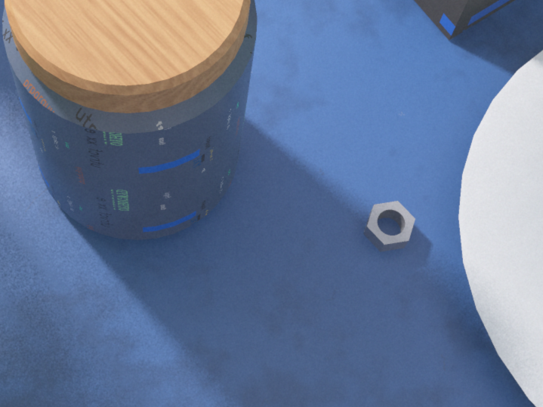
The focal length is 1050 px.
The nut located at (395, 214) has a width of 1.6 cm.
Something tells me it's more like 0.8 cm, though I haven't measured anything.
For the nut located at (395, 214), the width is 1.6 cm.
